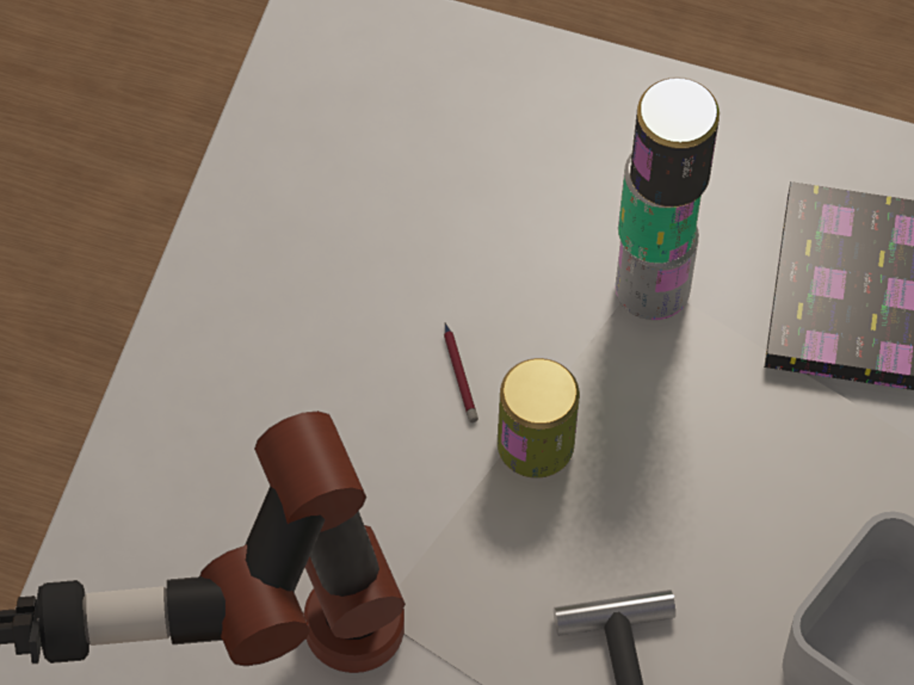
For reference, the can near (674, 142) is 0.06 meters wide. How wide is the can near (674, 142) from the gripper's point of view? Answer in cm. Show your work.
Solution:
Real size = 6.0 cm (as stated)
No estimate is needed, so the answer is 6.0 cm.
